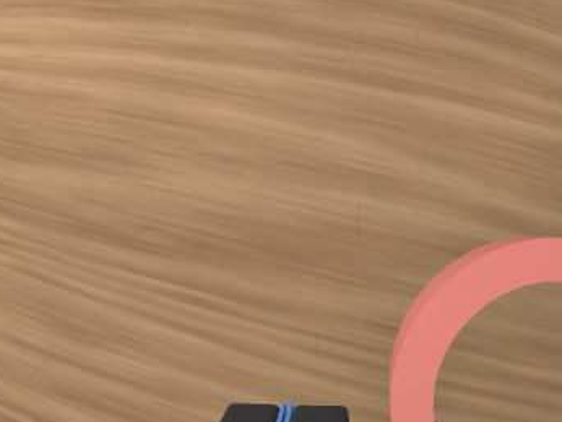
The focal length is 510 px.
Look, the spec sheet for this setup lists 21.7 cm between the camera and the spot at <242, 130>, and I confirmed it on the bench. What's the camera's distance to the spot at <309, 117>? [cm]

The depth is 21.2 cm.

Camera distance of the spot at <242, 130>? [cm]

21.7 cm.

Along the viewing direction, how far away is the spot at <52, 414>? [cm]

Depth: 23.4 cm.

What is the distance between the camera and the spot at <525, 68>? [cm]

The depth is 19.4 cm.

